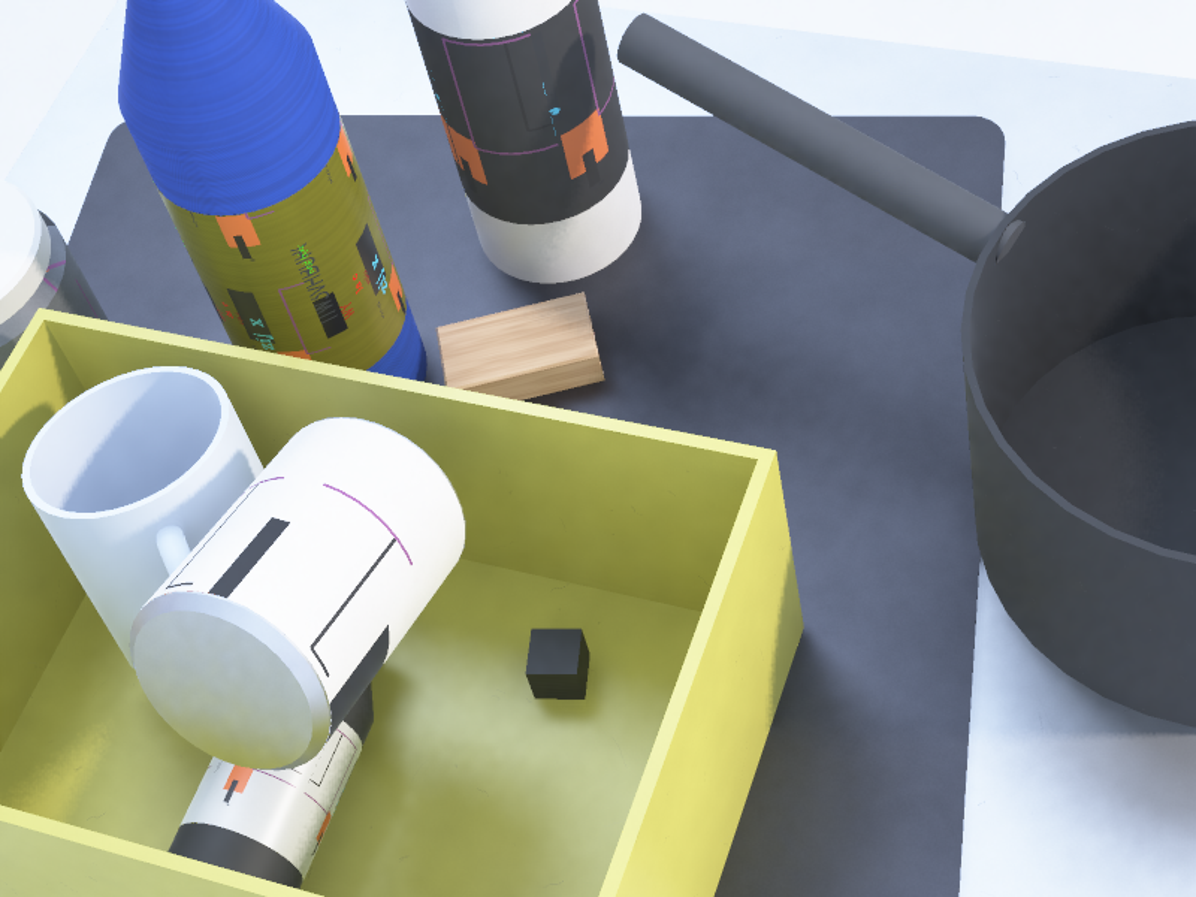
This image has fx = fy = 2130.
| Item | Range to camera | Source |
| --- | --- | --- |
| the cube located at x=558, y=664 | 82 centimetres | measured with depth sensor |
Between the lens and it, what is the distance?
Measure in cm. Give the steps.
Depth = 82.0 cm (as stated)
No estimate is needed, so the answer is 82.0 cm.
